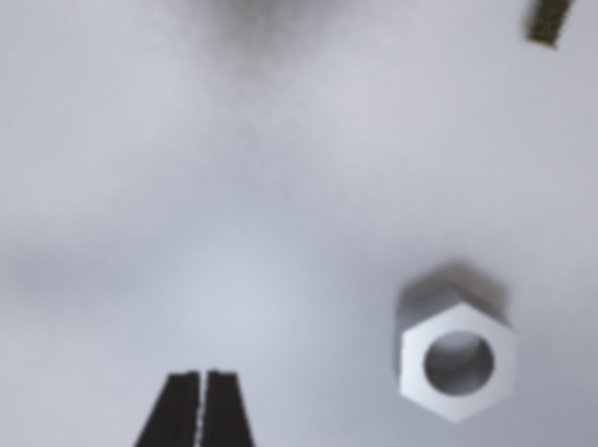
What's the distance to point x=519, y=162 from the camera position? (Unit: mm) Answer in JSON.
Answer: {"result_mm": 242}
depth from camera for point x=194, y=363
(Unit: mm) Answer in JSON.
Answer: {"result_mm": 256}
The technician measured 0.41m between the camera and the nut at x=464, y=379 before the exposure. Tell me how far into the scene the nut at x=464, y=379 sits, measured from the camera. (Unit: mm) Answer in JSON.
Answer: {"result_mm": 410}
